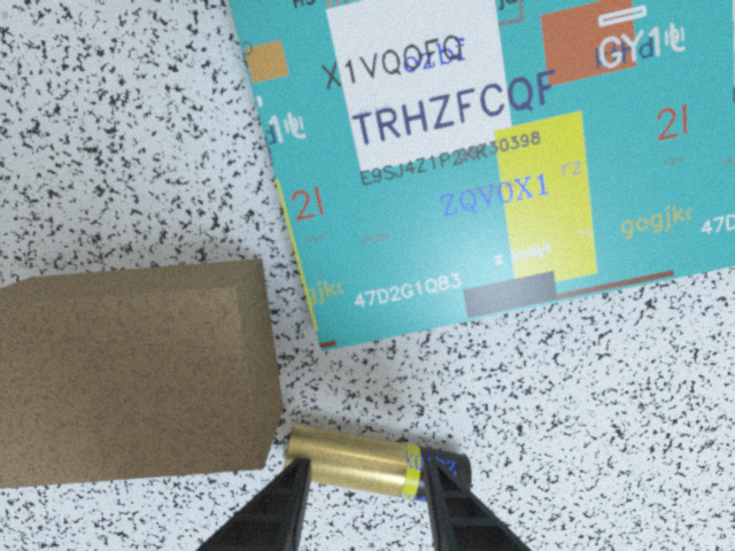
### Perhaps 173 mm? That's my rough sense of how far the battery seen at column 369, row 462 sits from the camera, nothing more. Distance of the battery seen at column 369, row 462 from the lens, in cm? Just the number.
15.9

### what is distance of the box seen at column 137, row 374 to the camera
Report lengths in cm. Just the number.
12.8

